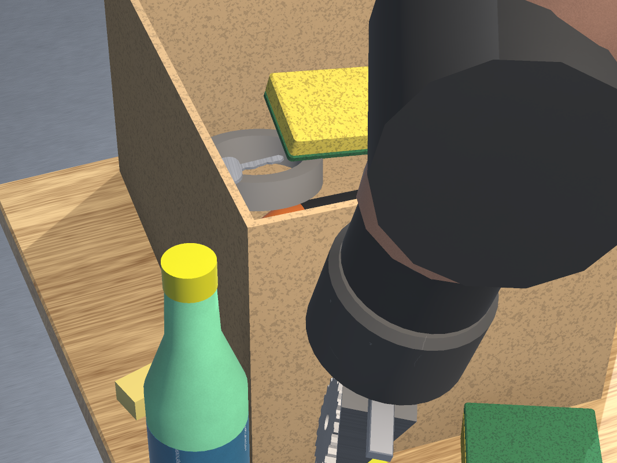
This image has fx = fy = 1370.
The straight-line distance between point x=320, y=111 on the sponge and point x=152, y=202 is 15 cm.
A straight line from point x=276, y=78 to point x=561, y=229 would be 59 cm long.
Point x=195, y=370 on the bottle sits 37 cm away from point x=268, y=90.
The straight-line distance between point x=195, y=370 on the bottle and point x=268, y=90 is 37 cm.
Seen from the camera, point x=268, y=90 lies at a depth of 105 cm.
